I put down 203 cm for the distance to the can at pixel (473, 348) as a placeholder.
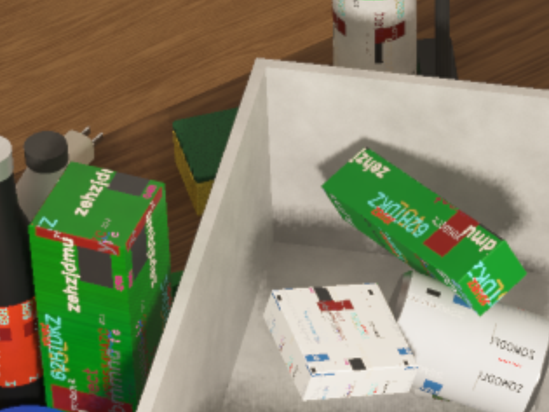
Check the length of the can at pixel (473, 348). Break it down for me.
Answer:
Depth ≈ 243.1 cm
Endpoints: (398, 324), (544, 375)
Size in pixels = √((544 − 398)² + (375 − 324)²) = 155 px
Focal length ≈ 3640 px
Actual size = depth × size in pixels ÷ focal length = 243.1 × 155 ÷ 3640 = 10.4 cm
